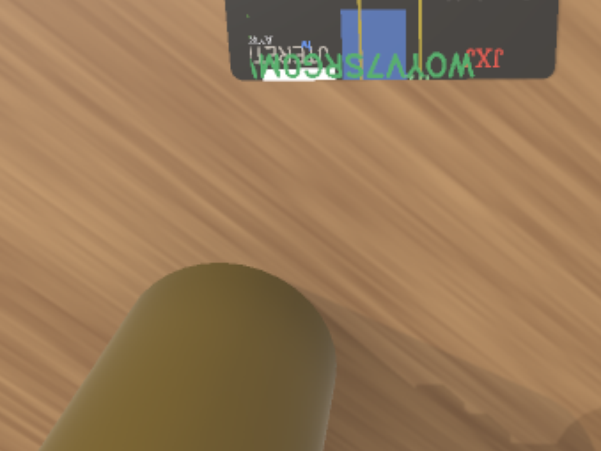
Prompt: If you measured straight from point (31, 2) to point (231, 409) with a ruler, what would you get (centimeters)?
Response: 12.1 centimeters.

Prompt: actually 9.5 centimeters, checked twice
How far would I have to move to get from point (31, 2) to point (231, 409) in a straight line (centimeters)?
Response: 9.5 centimeters.

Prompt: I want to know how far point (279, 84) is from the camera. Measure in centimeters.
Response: 19.8 centimeters.

